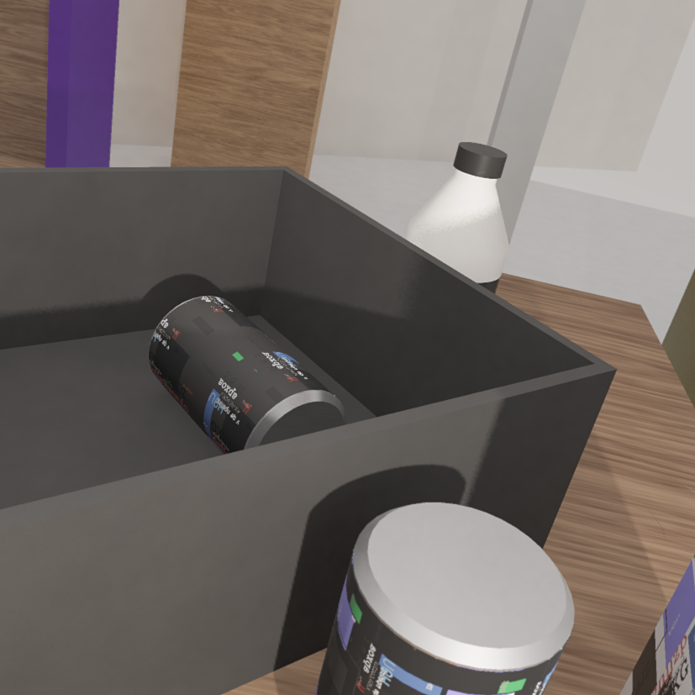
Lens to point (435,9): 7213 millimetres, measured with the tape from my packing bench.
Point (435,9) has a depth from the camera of 7213 millimetres.
